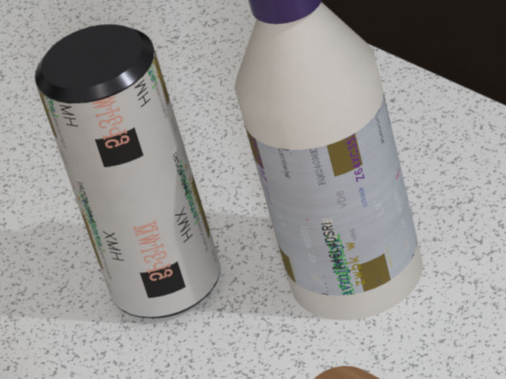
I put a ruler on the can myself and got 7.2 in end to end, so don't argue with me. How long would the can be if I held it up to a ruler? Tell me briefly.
It's 7.2 in long.

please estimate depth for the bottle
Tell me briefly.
45.8 in from the camera.

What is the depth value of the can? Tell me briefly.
47.6 in.

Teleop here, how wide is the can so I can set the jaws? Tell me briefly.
2.7 in

